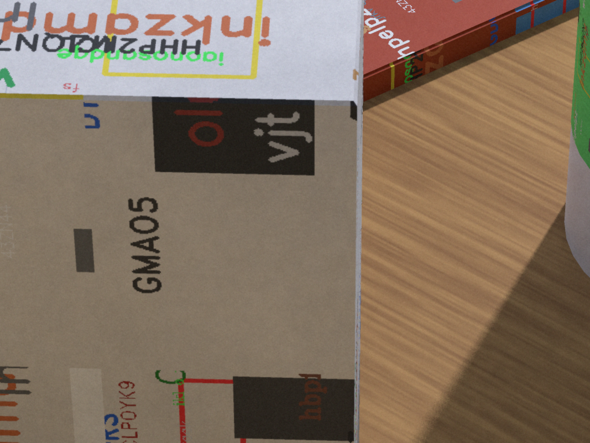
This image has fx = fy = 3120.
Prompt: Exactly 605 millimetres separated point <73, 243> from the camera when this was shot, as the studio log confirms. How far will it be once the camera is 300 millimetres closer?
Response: That would be 305 millimetres.

